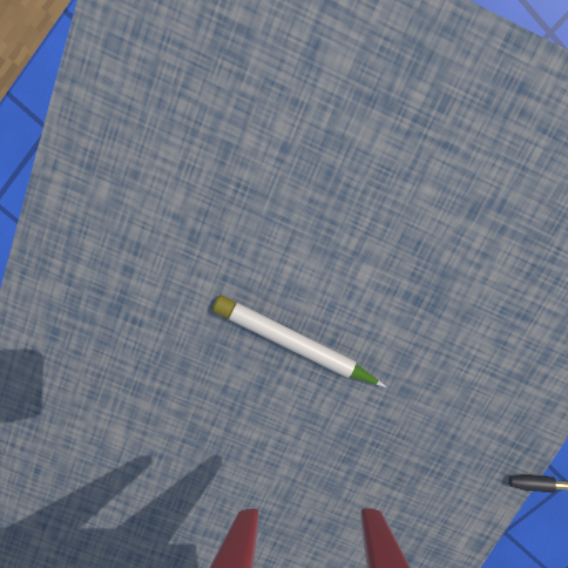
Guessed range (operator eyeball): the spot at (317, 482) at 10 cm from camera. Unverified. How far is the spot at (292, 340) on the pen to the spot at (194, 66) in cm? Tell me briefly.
I'd say 12 cm.
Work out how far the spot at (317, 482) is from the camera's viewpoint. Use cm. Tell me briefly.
27.4 cm.
